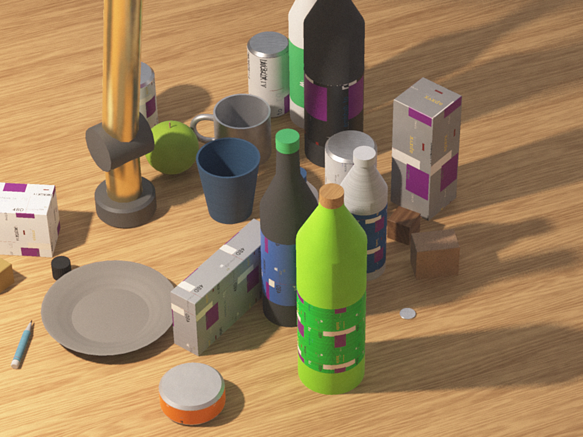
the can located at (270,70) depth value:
9.2 feet
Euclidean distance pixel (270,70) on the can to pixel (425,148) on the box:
1.1 feet
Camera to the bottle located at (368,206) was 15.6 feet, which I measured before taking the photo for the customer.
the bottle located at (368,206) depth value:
15.6 feet
